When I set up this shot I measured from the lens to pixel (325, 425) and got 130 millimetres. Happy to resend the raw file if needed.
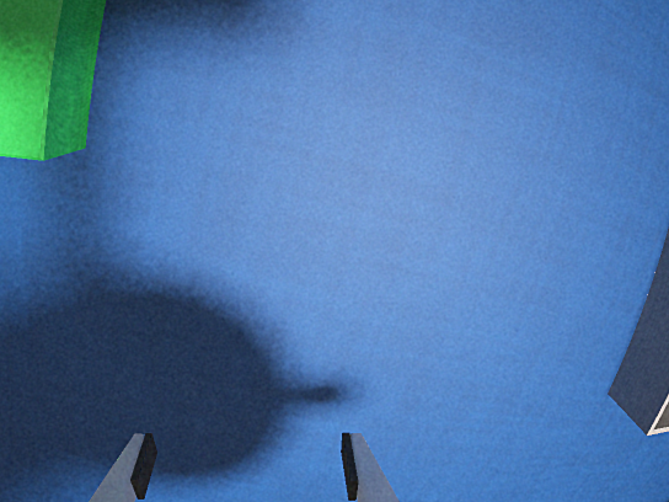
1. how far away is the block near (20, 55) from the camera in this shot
Around 66 millimetres
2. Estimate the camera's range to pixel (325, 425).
130 millimetres
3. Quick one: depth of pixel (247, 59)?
Around 95 millimetres
